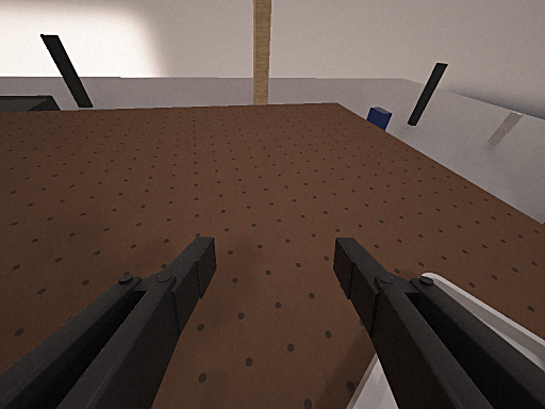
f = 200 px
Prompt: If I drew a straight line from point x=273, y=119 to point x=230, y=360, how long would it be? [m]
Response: 0.481

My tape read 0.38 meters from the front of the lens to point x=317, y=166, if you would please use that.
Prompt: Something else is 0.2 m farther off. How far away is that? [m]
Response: 0.58

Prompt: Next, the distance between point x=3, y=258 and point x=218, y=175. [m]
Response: 0.25

